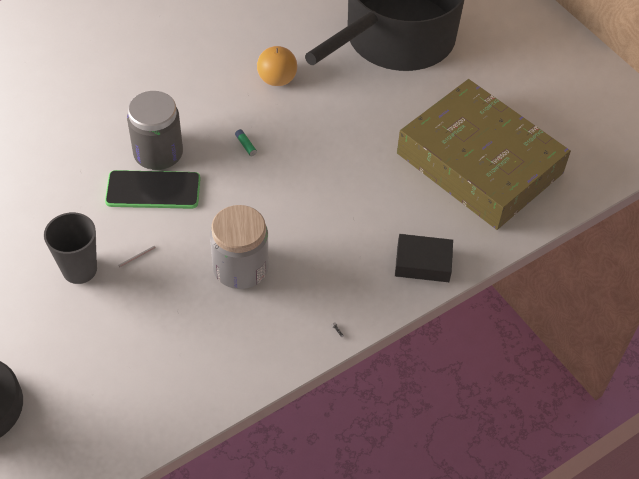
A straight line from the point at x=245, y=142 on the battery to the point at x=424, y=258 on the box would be 0.36 meters long.
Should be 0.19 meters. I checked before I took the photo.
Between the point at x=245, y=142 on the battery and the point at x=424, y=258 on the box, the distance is 0.19 meters.
